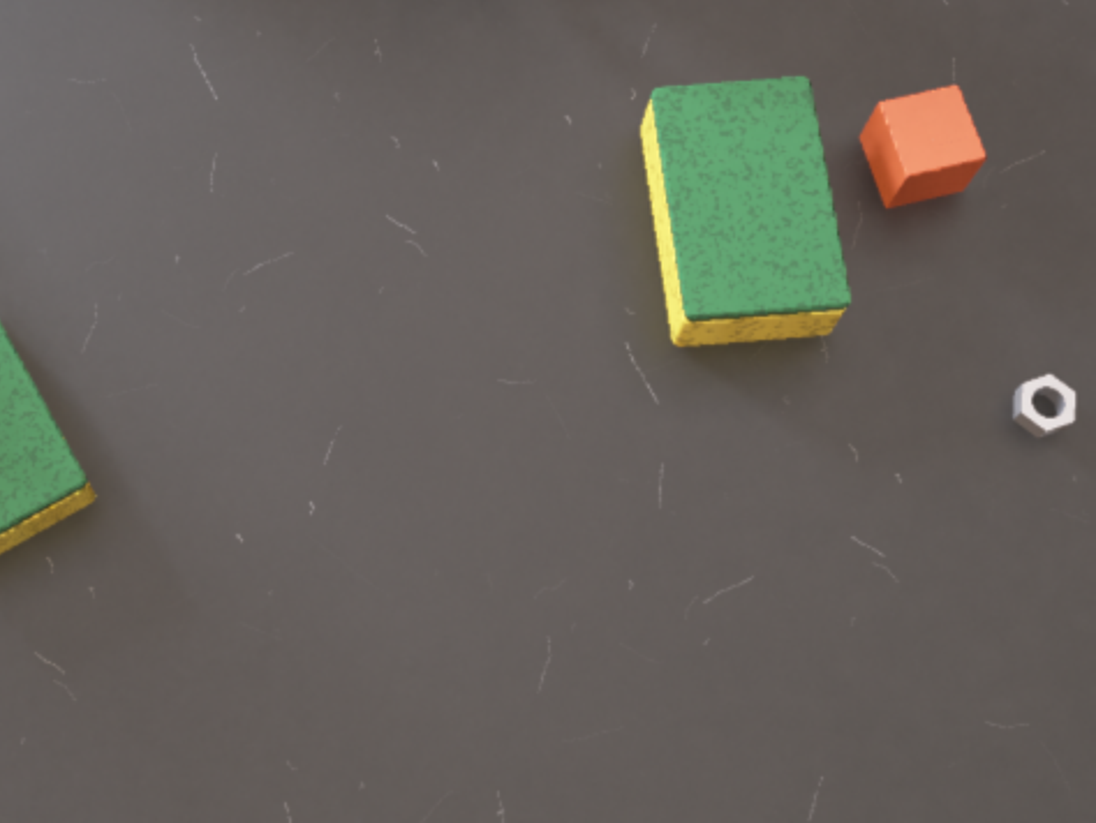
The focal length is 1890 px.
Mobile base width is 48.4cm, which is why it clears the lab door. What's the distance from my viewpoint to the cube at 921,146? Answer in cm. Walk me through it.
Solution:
Physical size ≈ 4.2 cm
Edges: (868, 159), (976, 133)
Size in the image = √((976 − 868)² + (159 − 133)²) = 111 px
Distance from the camera = focal length × physical size ÷ size in the image = 1890 × 4.2 ÷ 111 = 71.5 cm
